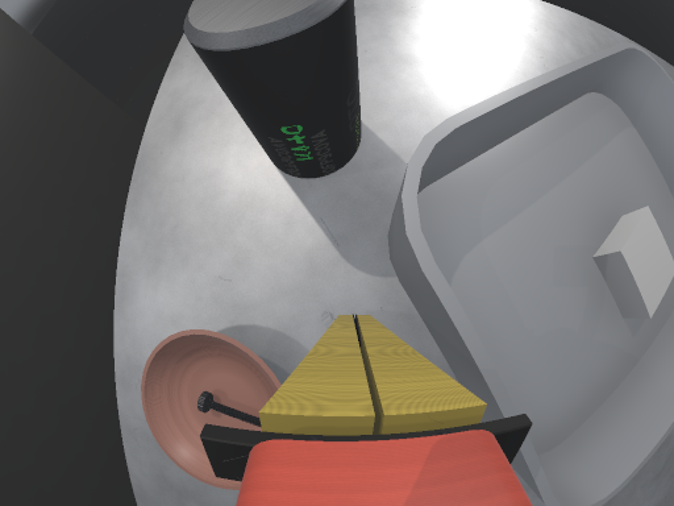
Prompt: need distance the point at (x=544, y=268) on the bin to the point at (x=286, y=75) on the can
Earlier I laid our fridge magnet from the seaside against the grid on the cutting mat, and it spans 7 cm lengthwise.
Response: Approximately 18.5 cm

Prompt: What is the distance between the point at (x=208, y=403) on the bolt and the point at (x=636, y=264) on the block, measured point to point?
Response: Approximately 29.6 cm

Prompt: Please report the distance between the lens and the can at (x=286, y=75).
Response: Approximately 9.1 cm

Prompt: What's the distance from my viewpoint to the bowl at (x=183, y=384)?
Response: Approximately 17.2 cm

